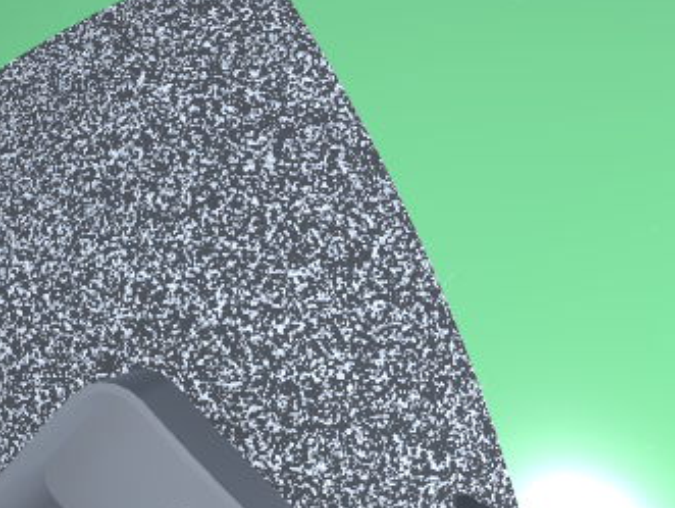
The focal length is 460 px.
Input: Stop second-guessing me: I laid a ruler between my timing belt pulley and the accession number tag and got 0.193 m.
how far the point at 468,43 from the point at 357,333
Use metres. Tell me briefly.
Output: The distance from the point at 468,43 to the point at 357,333 is 0.149 m.
